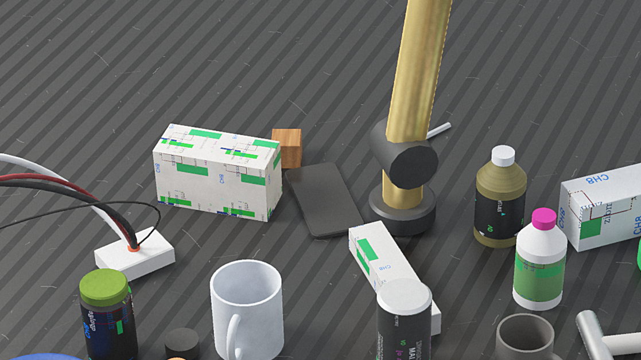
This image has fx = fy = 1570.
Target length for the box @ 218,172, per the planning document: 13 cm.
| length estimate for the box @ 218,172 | 18 cm. |
